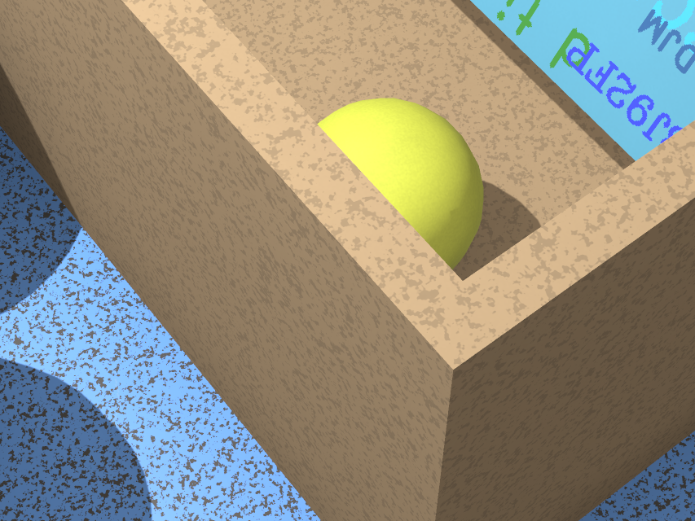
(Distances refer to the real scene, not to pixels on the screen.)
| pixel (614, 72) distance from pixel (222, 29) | 126 millimetres |
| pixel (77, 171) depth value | 489 millimetres |
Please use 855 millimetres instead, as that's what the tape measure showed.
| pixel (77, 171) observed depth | 855 millimetres |
